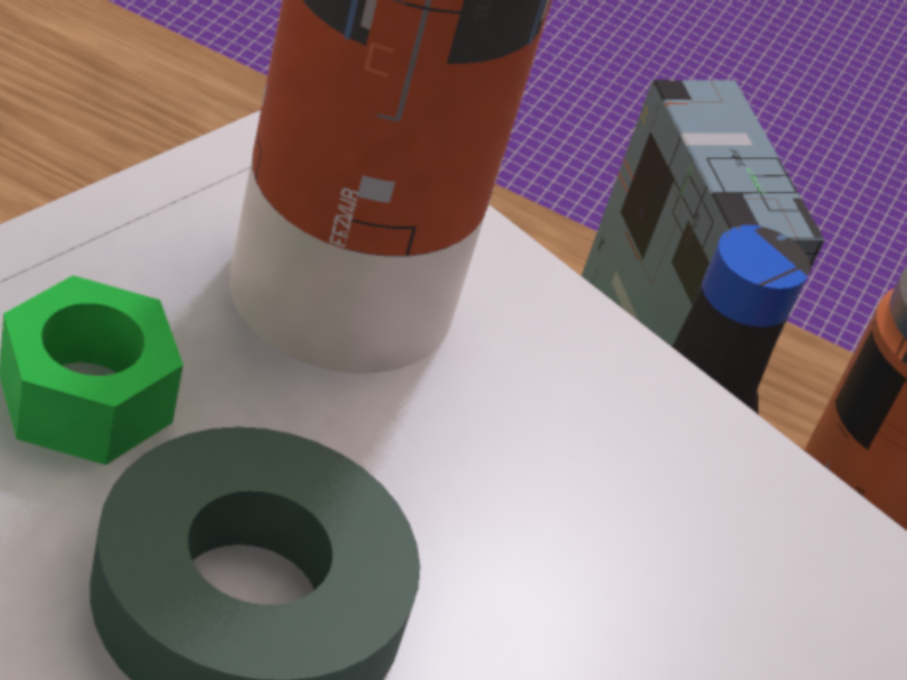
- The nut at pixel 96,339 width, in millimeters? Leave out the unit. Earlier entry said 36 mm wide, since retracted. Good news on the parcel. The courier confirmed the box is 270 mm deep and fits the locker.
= 43
